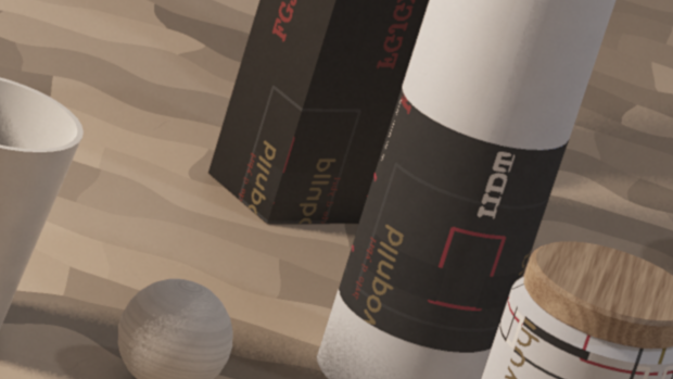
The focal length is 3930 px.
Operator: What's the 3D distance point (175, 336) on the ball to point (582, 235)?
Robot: Approx. 1.5 feet.
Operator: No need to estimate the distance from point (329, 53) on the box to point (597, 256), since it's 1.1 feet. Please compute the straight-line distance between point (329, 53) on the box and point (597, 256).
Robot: 1.1 feet.
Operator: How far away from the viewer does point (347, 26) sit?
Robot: Approx. 7.1 feet.
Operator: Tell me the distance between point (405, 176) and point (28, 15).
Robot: Approx. 1.6 feet.
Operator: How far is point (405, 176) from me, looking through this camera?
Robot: Approx. 6.5 feet.
